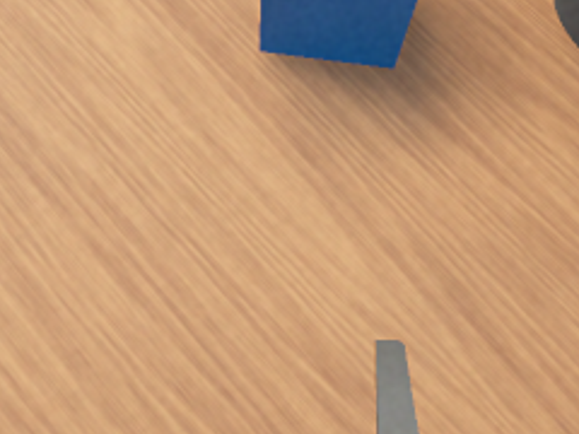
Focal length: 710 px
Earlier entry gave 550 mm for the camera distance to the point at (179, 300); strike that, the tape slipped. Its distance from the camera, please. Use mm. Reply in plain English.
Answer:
The point at (179, 300) is at a depth of 181 mm.
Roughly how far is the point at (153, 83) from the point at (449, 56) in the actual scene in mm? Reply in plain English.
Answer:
The point at (153, 83) and the point at (449, 56) are 89 mm apart.
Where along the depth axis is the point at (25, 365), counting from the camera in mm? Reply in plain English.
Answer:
The point at (25, 365) has a depth from the camera of 174 mm.
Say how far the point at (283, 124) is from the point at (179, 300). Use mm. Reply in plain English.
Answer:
Between the point at (283, 124) and the point at (179, 300), the distance is 57 mm.
